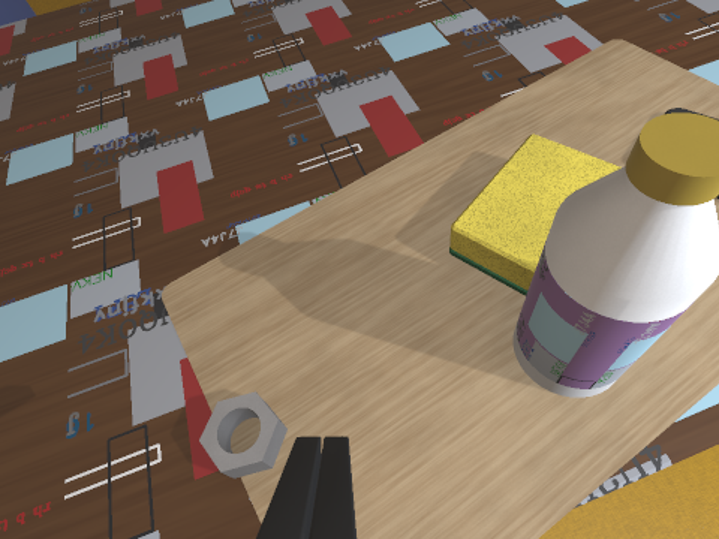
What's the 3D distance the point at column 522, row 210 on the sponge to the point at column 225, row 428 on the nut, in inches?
8.9 inches.
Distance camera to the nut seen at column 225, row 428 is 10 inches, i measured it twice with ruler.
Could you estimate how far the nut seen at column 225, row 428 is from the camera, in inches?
10 inches.
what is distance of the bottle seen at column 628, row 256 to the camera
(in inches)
6.2 inches.
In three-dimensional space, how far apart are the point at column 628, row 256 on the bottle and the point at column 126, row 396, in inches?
11.2 inches.
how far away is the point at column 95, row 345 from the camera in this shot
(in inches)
12.2 inches.
